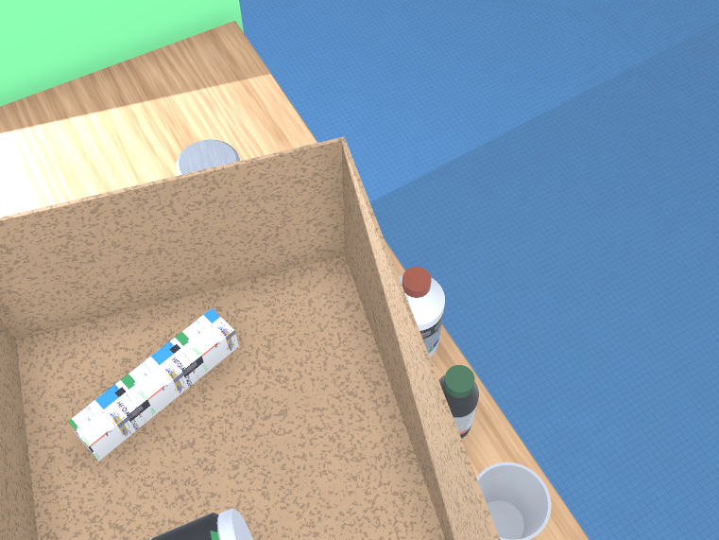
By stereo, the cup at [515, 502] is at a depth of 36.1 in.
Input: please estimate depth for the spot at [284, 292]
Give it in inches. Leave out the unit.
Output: 41.7
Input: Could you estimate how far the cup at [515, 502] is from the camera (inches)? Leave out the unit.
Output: 36.1
